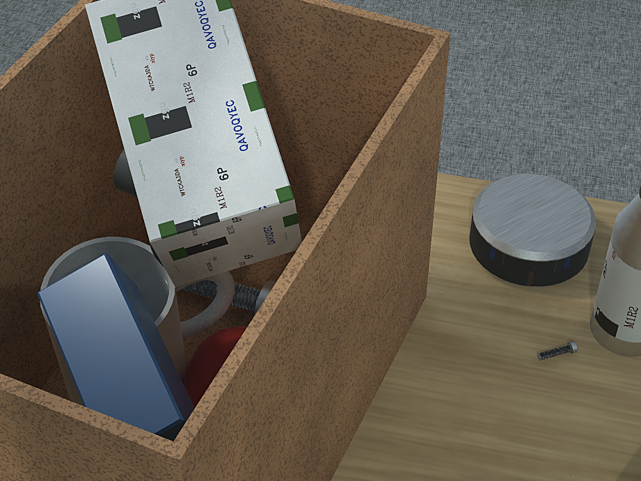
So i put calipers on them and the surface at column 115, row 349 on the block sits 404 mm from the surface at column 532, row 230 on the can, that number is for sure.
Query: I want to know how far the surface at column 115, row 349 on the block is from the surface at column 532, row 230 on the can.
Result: 404 mm
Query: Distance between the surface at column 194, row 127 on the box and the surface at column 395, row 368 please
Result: 317 mm
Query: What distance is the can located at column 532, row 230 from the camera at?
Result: 931 mm
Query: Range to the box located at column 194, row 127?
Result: 647 mm
